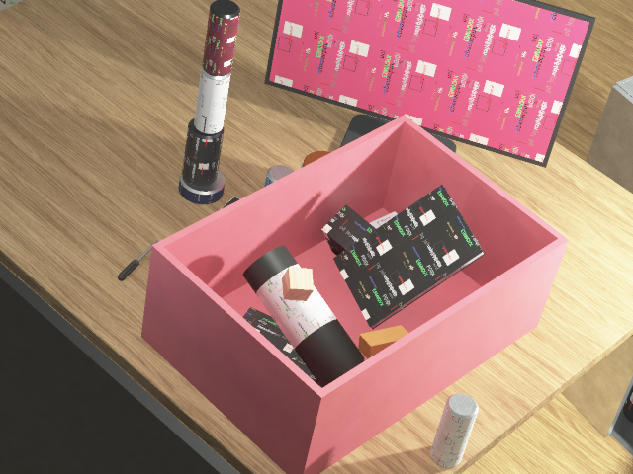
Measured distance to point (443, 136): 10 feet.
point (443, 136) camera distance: 10 feet
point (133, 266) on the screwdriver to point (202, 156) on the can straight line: 0.8 feet
